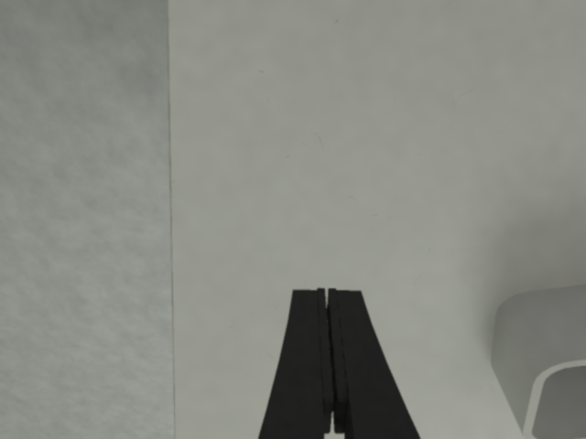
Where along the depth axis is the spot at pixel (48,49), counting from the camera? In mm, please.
780

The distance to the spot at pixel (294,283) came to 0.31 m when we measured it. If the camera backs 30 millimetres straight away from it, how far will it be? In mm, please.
340

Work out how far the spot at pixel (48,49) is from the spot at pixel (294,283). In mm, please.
826

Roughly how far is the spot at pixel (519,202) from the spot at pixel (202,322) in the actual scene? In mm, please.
279

